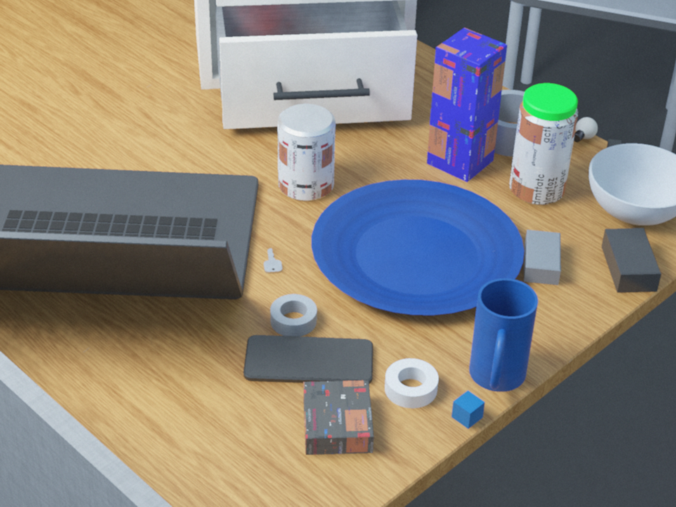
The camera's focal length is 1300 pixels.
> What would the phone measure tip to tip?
approximately 14 centimetres
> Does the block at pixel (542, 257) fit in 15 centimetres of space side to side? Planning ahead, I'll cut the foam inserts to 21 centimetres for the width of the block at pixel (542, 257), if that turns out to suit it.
yes
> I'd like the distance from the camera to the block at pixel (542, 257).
approximately 161 centimetres
